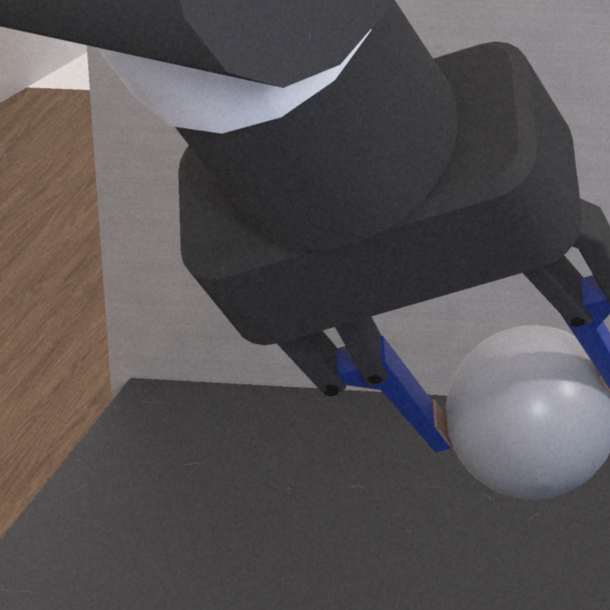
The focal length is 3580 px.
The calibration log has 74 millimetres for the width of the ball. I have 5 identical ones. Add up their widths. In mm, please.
That would be 370 millimetres.
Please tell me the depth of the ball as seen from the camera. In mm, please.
The camera is 1589 millimetres from the ball.
